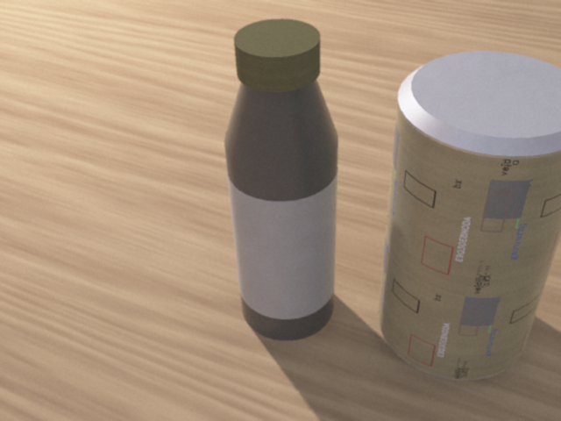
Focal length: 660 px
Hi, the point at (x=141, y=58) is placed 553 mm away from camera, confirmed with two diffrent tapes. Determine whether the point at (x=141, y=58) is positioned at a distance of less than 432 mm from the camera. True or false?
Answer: False
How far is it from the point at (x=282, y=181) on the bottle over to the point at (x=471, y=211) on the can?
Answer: Straight line: 72 mm.
